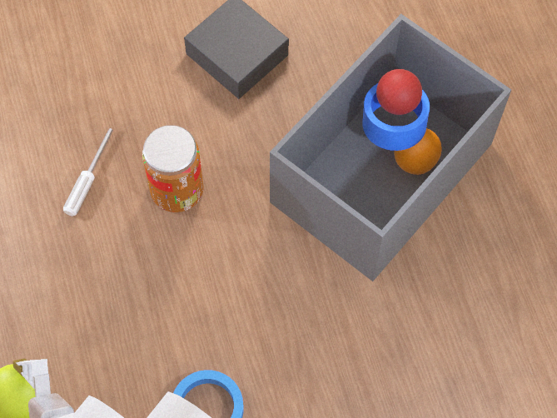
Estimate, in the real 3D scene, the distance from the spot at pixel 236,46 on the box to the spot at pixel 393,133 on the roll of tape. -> 0.31 metres.
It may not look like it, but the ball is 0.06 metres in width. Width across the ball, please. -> 0.06 metres.
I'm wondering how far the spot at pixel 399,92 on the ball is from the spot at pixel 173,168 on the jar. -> 0.32 metres.
